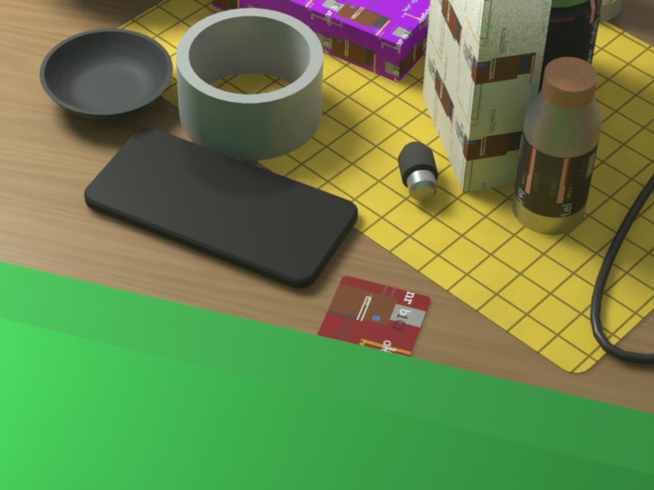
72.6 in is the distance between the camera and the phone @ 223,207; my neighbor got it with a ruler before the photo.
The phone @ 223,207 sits 72.6 in from the camera.
